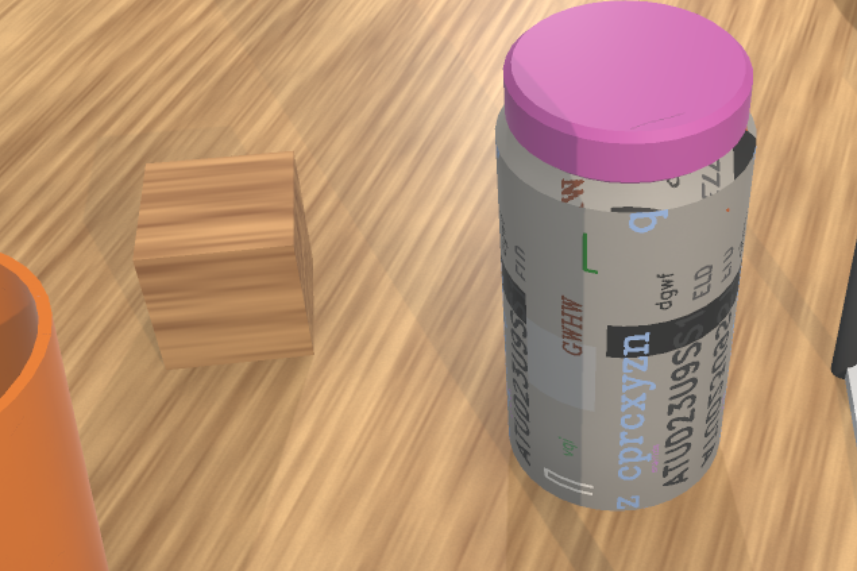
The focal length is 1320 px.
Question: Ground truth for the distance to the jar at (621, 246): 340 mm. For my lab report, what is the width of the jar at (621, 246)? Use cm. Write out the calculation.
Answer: Depth = 34.0 cm (as stated)
Opposite edges: (501, 255), (741, 255)
Size in pixels = 741 - 501 = 240 px
True size = depth * size in pixels / focal length = 34.0 * 240 / 1320 = 6.2 cm
